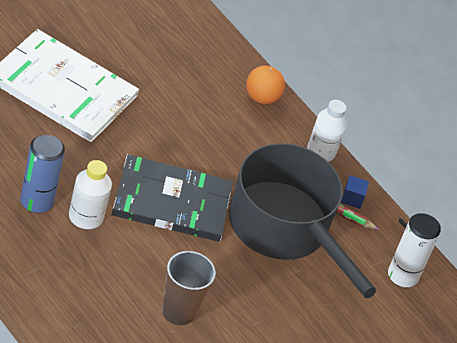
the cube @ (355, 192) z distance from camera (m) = 3.08
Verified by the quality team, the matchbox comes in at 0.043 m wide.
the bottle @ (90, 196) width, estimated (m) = 0.06
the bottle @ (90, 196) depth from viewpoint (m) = 2.87
